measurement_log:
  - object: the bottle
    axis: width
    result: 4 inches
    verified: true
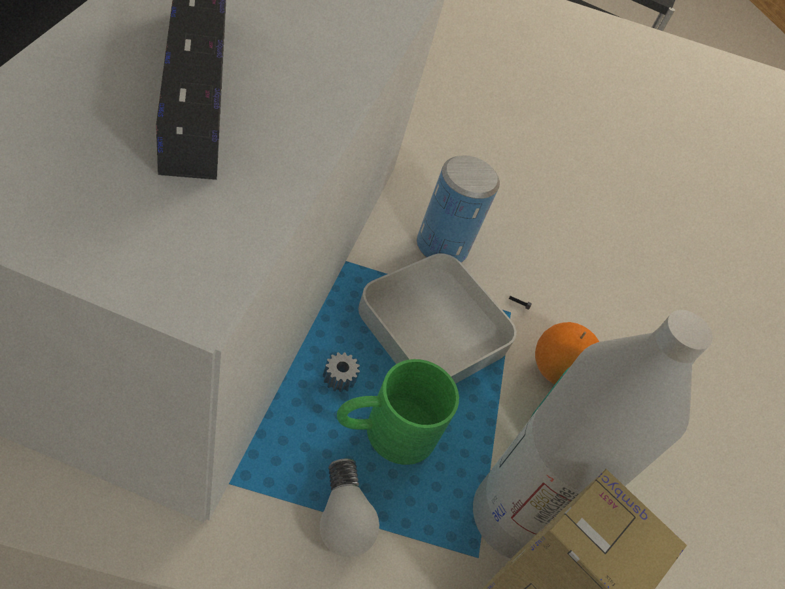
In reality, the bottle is 4 inches wide.
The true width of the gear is 1.5 inches.
